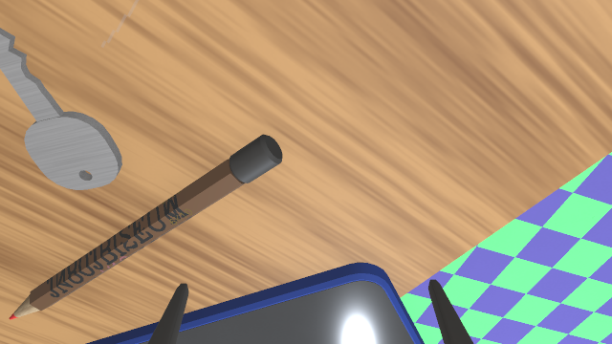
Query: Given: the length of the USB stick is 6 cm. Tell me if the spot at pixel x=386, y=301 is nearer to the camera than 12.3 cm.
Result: No.
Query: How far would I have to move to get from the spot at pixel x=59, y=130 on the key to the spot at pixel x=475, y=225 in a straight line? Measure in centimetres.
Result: Just about 13.3 cm.
